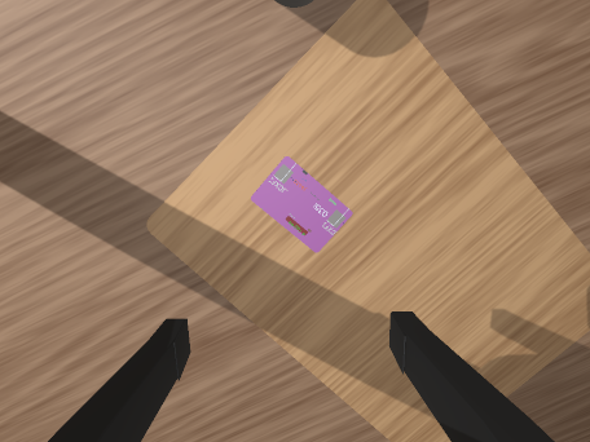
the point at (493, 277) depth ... 41 centimetres.
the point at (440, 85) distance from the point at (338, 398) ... 34 centimetres.
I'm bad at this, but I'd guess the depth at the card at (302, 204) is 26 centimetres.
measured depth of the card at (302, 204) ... 37 centimetres.
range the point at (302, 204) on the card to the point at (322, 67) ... 12 centimetres.
